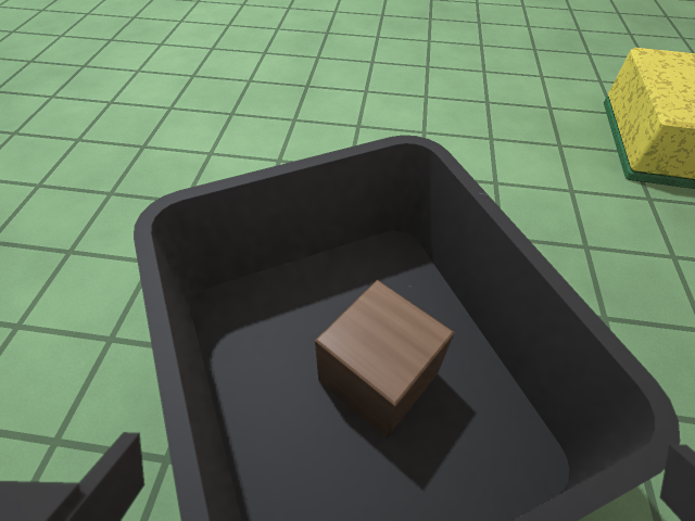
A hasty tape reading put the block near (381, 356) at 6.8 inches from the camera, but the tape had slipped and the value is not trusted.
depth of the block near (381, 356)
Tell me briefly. The camera is 5.8 inches from the block near (381, 356).
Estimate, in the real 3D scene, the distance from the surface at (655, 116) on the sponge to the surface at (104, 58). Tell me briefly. approx 15 inches
